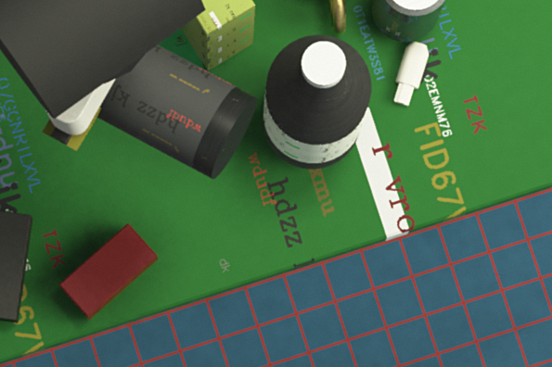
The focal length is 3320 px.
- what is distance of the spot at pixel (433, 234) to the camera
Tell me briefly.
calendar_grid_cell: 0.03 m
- The depth of the spot at pixel (433, 234) is 3.3 m.
